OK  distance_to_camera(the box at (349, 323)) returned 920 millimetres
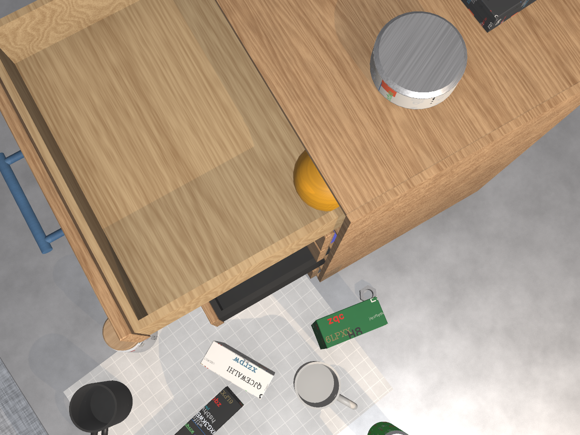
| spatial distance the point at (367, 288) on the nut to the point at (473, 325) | 183 millimetres |
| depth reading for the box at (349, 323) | 920 millimetres |
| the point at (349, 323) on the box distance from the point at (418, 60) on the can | 434 millimetres |
